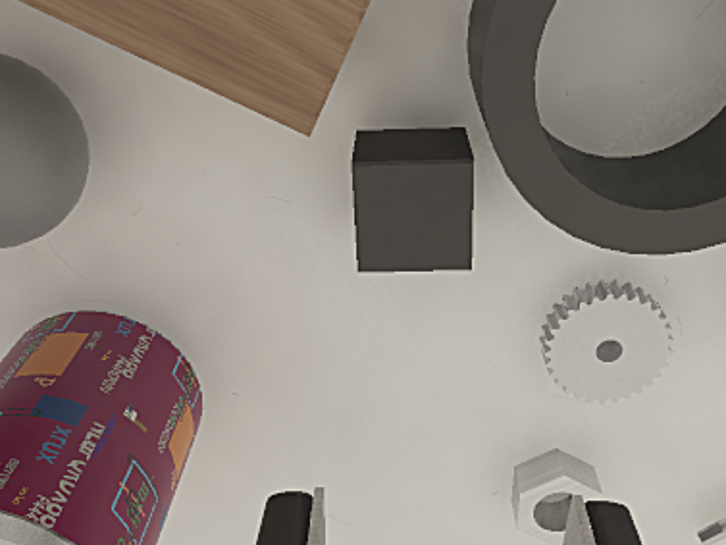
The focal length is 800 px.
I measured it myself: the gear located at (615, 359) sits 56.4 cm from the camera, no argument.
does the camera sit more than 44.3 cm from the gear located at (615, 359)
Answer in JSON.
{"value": true}
